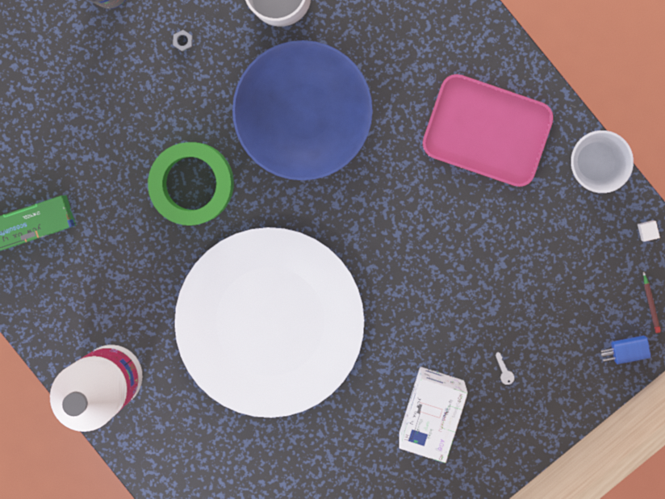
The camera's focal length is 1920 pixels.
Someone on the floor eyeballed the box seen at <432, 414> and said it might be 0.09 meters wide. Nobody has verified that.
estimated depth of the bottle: 2.45 meters
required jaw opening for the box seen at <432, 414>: 0.07 meters
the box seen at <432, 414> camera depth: 2.57 meters
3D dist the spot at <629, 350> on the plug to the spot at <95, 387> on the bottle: 0.74 meters
